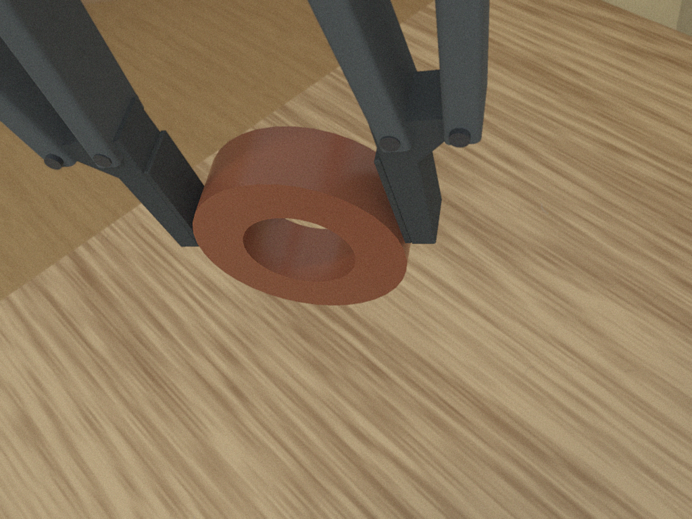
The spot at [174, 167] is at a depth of 20.3 cm.
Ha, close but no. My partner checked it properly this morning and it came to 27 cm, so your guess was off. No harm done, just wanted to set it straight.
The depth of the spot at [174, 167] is 27 cm.
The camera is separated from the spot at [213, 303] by 66.2 cm.
